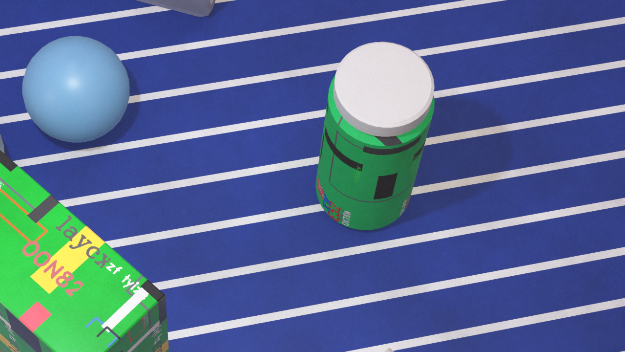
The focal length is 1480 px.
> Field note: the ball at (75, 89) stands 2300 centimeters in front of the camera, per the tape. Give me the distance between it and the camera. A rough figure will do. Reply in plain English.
2300 centimeters can't be right. It looks like about 96 centimeters.
